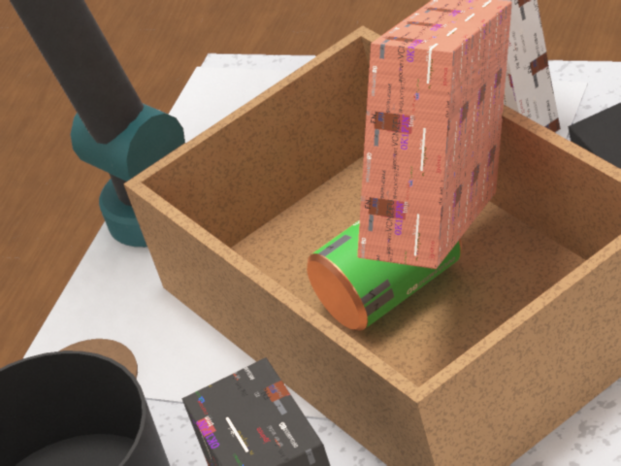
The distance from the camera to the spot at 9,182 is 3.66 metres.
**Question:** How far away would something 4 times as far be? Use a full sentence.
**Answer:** That comes to 14.64 metres.

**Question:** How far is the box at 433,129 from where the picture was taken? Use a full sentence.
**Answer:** Measured from the camera, the box at 433,129 is 1.74 metres away.

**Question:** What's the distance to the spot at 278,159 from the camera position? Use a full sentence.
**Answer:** Along the camera's viewing axis, the spot at 278,159 is 2.15 metres out.

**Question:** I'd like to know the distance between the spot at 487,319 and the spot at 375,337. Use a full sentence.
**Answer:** Measured point to point, the spot at 487,319 and the spot at 375,337 are 0.12 metres apart.

